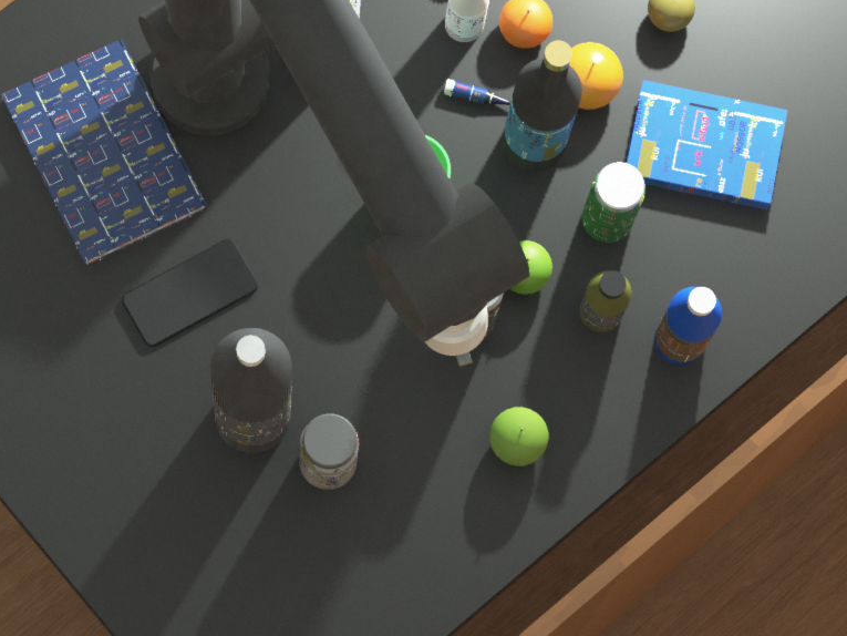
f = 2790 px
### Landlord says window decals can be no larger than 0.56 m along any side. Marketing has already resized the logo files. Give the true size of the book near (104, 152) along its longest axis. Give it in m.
Roughly 0.23 m.

